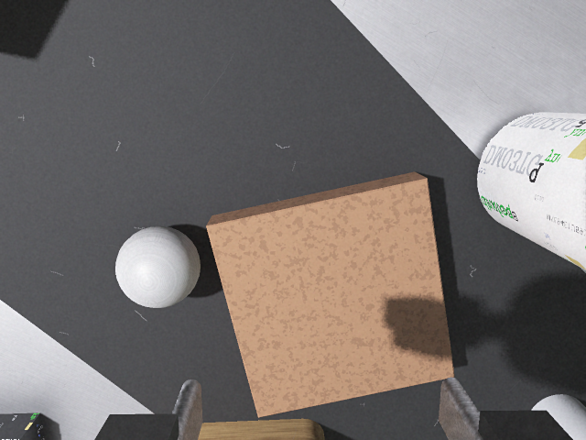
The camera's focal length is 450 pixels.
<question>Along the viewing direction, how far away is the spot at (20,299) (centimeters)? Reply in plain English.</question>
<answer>Measured from the camera, the spot at (20,299) is 26.4 centimetres away.</answer>
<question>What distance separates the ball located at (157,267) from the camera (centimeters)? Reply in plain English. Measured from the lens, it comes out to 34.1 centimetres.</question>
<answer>The ball located at (157,267) is at a depth of 34.1 centimetres.</answer>
